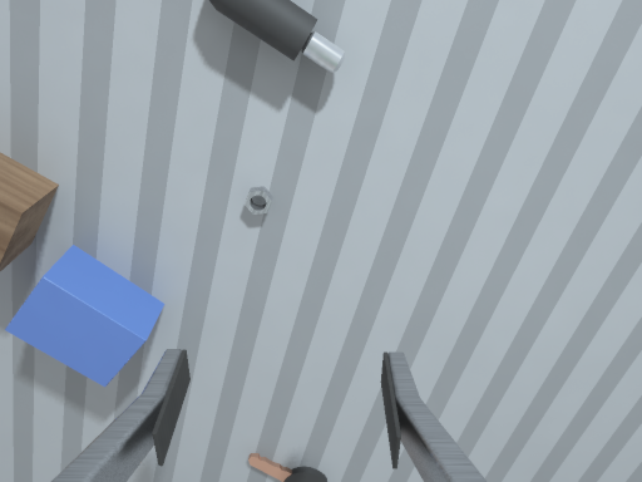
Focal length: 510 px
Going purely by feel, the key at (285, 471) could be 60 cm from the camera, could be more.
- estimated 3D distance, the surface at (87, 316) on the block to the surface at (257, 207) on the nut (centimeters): 7.9
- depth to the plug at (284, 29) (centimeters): 16.2
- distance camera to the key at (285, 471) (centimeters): 27.3
